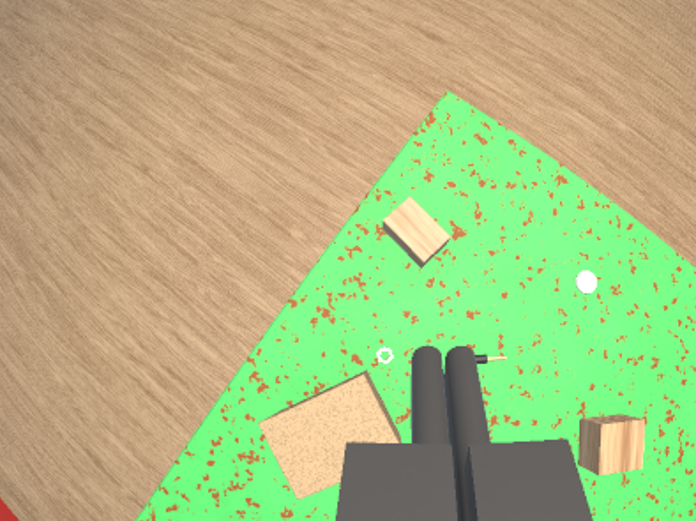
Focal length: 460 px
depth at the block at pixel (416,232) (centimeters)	38.6
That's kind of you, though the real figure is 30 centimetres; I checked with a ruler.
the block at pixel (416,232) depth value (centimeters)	30
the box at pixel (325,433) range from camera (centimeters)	23.9
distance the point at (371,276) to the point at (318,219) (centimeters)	53.3
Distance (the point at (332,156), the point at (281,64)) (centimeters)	25.3
